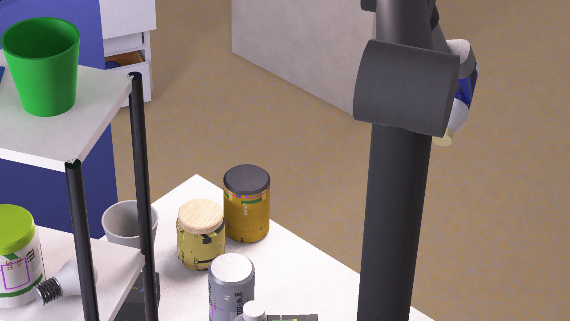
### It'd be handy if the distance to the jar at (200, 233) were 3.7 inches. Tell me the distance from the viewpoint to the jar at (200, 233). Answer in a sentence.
That's 66.2 inches.

